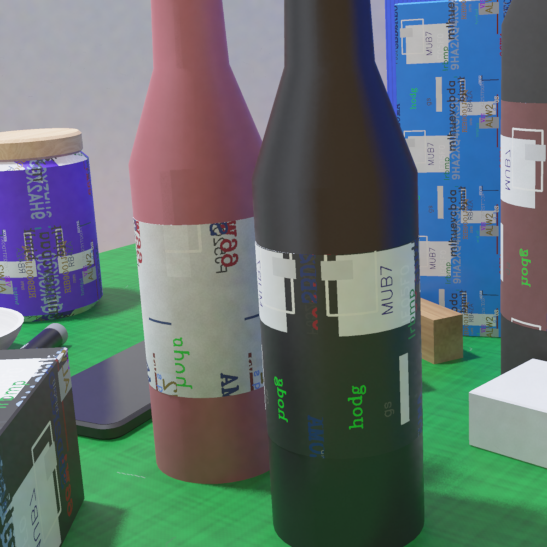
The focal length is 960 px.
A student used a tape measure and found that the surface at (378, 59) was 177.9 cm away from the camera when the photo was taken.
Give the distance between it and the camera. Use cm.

It's 177.9 centimetres.

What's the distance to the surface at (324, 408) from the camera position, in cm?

The depth is 38.1 centimetres.

